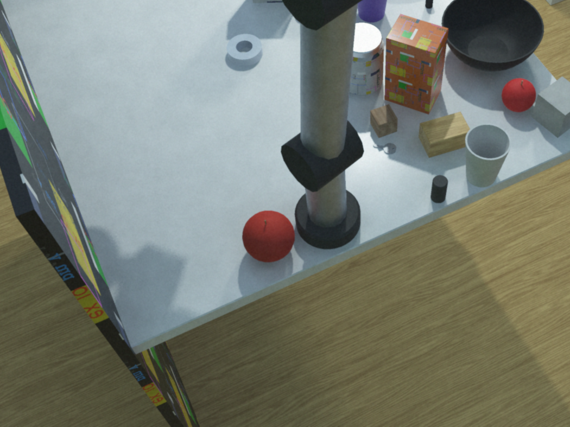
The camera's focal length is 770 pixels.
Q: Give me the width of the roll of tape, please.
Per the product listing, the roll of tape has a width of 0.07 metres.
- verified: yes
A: 0.07 metres.
